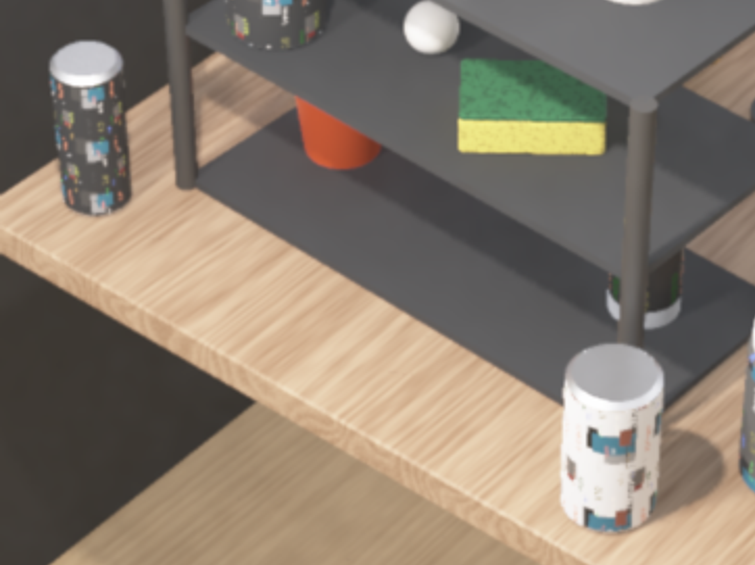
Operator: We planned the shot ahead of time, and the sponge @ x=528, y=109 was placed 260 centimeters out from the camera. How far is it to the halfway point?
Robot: 130 centimeters
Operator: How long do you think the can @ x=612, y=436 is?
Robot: 16 centimeters
